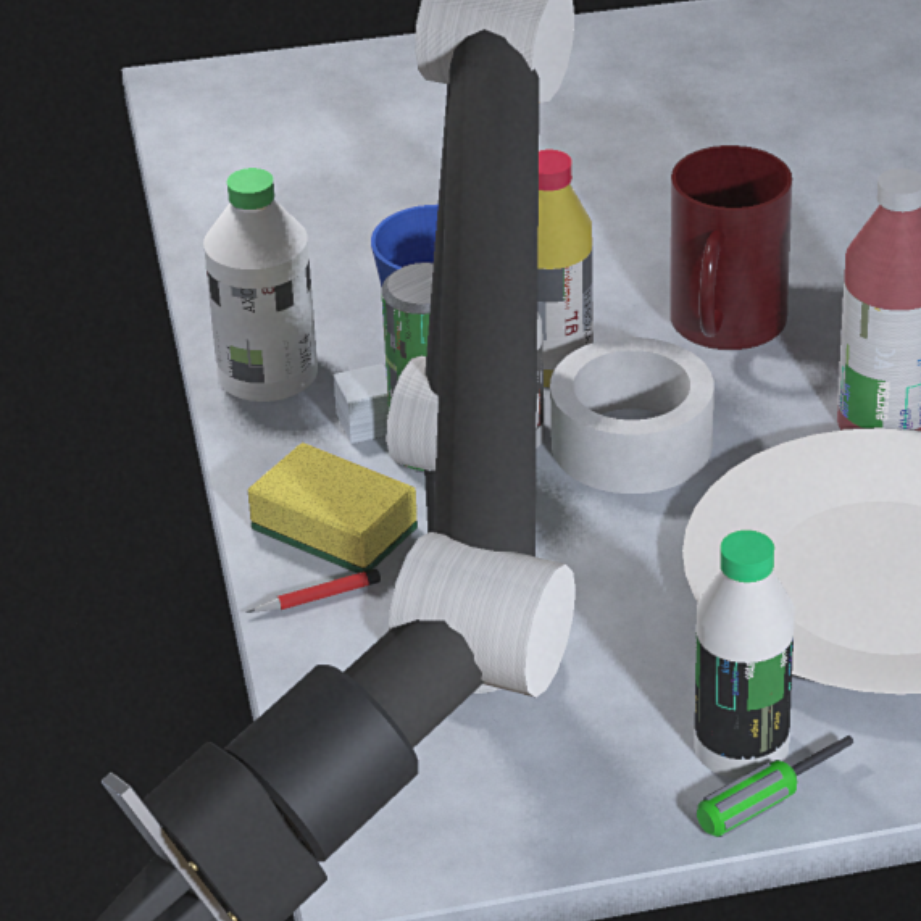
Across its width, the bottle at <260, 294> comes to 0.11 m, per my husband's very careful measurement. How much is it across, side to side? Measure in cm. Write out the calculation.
Actual size ~ 11.0 cm (from the question)
No estimate is needed, so the answer is 11.0 cm.
